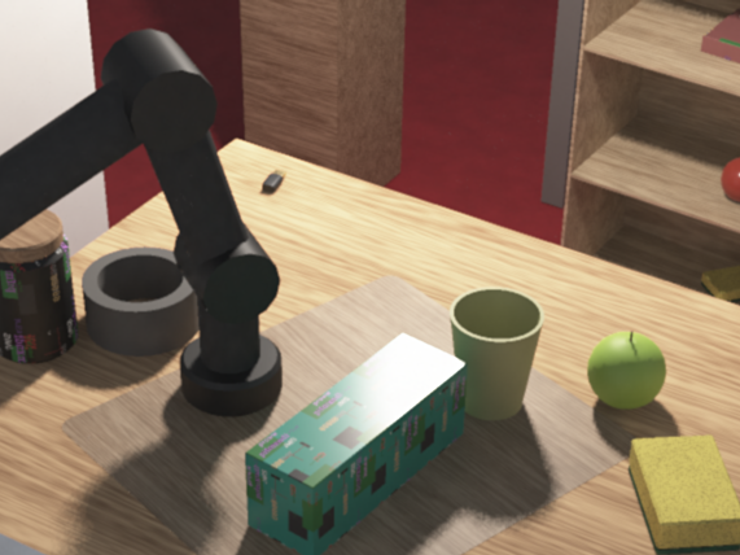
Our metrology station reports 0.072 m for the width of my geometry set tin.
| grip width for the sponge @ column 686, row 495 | 0.07 m |
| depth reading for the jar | 1.41 m |
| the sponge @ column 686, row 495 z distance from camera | 1.3 m |
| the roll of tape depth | 1.45 m |
